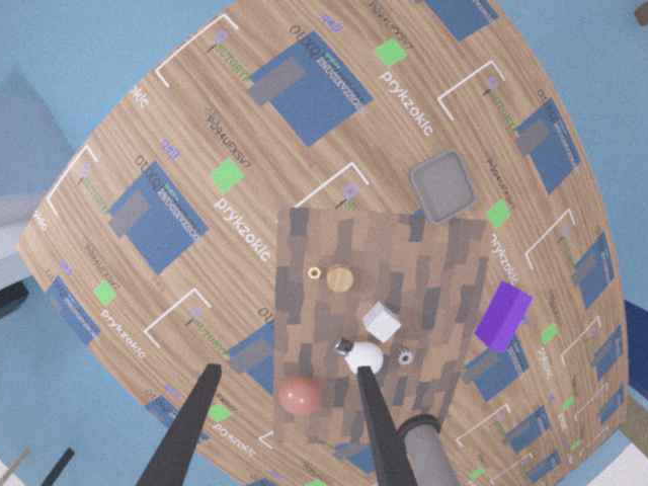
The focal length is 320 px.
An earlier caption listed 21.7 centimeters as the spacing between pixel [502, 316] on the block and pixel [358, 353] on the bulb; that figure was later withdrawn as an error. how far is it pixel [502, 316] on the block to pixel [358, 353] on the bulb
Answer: 24.3 centimeters
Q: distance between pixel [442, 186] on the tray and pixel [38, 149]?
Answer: 138 centimeters
